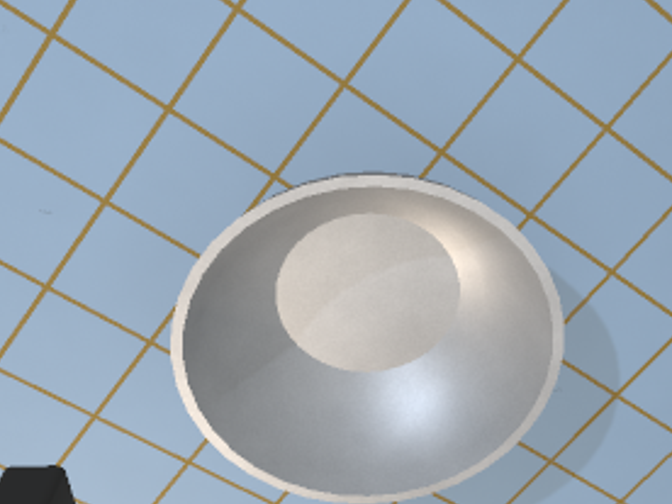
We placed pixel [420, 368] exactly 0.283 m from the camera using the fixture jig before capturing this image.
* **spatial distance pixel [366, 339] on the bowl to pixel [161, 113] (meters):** 0.088
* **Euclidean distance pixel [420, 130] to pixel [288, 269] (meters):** 0.055
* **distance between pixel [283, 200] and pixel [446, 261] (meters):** 0.063
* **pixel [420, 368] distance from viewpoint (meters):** 0.283
